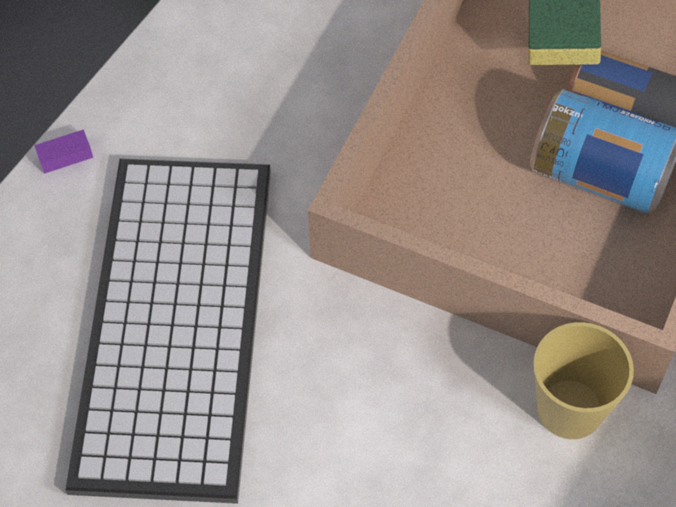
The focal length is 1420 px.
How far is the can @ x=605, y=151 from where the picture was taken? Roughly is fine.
114 centimetres
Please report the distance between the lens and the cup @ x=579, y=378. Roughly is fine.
111 centimetres
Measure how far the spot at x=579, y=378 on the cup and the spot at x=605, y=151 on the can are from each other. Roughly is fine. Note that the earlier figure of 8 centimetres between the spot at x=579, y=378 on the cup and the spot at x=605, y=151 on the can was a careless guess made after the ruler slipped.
19 centimetres
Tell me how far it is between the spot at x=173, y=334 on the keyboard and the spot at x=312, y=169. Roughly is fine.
20 centimetres
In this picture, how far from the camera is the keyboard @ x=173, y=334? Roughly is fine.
112 centimetres
